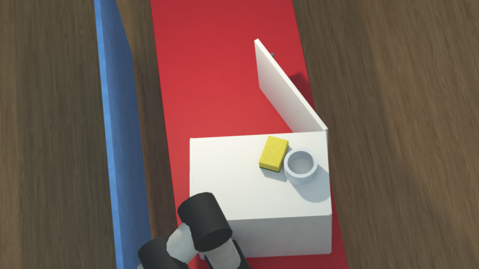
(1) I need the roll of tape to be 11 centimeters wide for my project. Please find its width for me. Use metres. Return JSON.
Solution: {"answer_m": 0.09}
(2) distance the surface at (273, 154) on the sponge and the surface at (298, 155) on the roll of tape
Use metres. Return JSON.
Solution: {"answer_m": 0.07}
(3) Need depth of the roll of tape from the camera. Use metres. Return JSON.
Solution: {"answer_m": 2.89}
